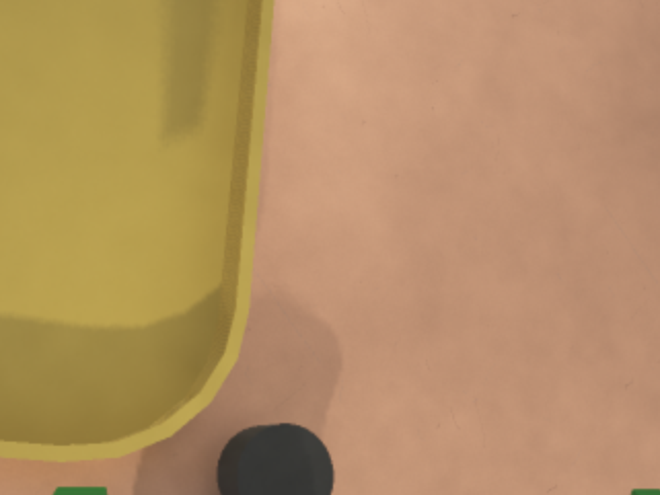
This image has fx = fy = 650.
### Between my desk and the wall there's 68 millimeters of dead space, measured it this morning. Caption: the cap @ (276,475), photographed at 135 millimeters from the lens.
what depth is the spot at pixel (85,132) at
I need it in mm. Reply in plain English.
The depth of the spot at pixel (85,132) is 153 millimeters.

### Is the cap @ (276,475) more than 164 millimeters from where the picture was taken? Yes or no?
no

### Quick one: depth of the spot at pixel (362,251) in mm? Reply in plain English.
The spot at pixel (362,251) sits 180 millimeters from the camera.

